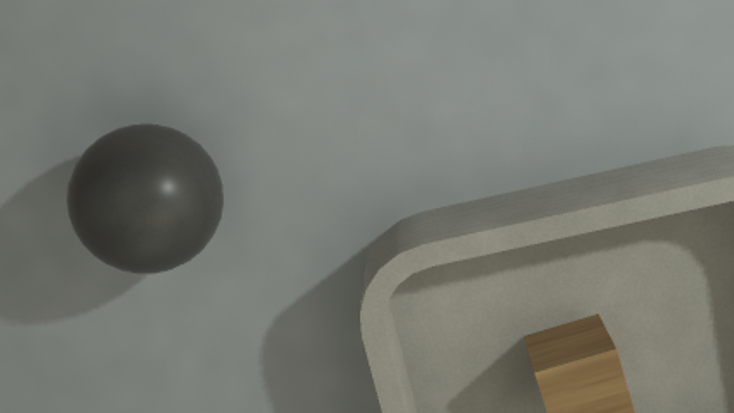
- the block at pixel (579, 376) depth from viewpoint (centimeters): 24
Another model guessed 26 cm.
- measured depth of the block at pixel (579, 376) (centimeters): 24
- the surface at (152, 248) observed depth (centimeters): 22
